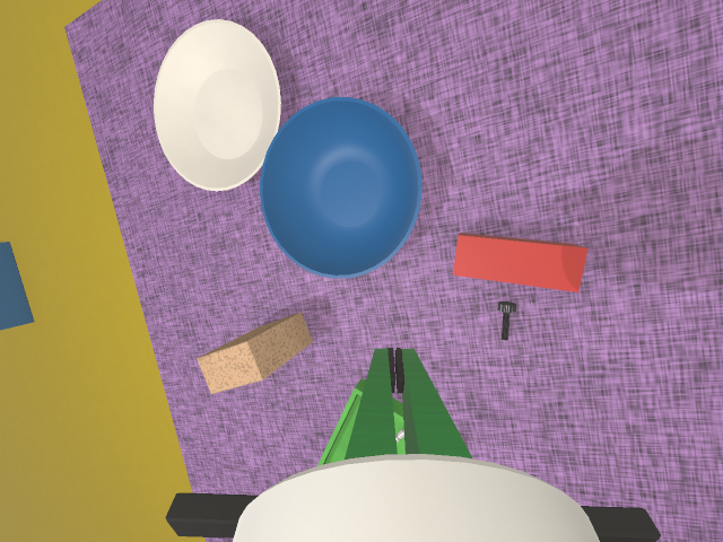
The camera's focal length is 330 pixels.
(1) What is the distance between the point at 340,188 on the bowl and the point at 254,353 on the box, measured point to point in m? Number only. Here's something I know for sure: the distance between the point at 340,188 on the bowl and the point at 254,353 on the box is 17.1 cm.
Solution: 0.171
